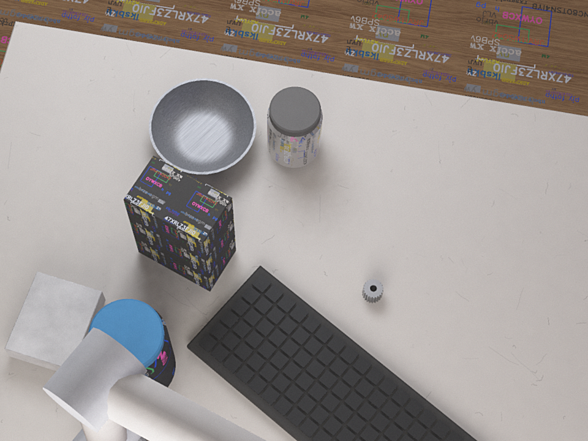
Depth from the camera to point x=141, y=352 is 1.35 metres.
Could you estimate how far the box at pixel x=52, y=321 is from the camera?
About 1.48 metres.
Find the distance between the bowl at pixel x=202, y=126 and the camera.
About 1.62 metres.
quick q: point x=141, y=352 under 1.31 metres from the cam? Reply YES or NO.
NO.
